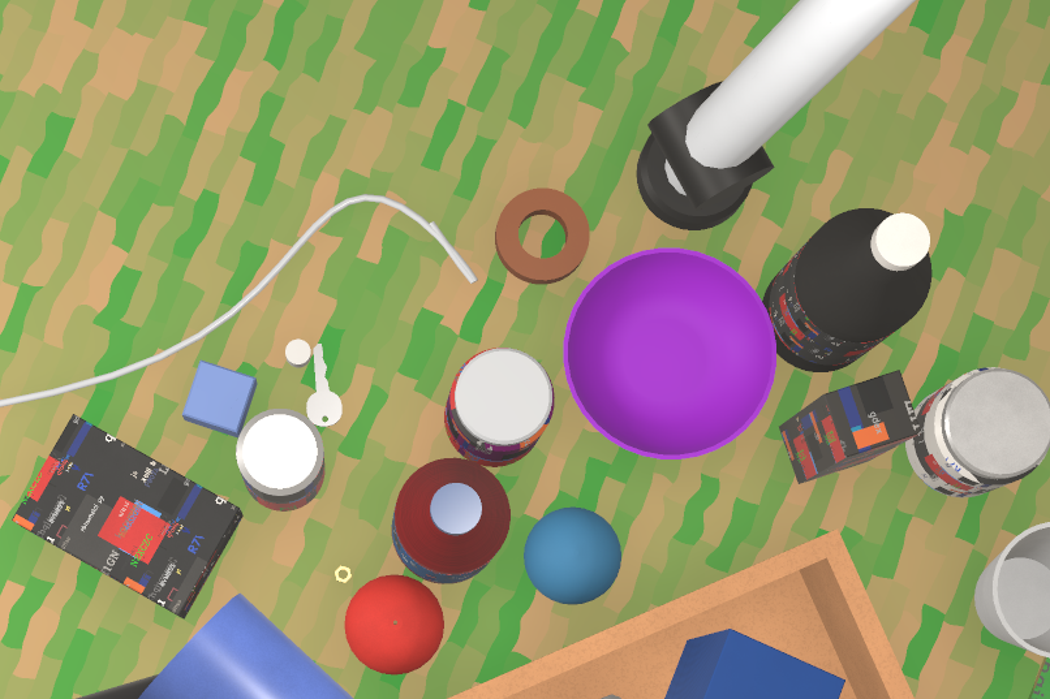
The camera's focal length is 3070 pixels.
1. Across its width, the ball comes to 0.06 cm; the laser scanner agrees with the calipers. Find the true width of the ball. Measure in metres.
About 0.06 m, going by the photo. Is 0.06 cm a typo?
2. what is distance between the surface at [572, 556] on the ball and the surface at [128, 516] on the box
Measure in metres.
roughly 0.28 m
